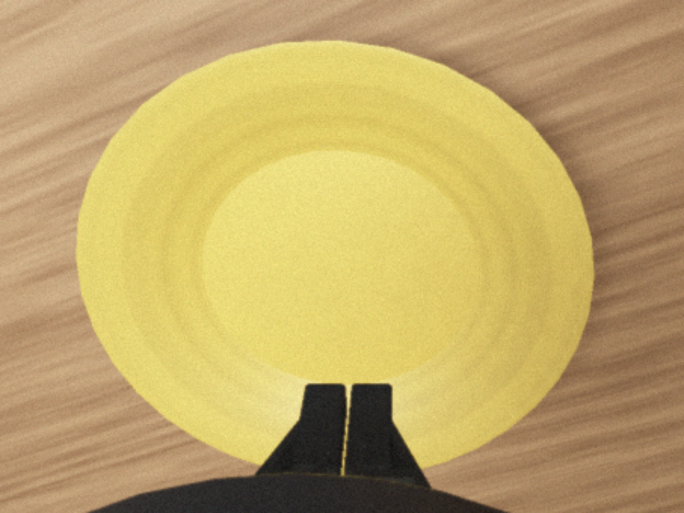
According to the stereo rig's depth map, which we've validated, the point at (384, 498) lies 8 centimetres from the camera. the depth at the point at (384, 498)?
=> The answer is 8 centimetres.
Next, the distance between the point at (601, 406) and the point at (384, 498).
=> 40 centimetres
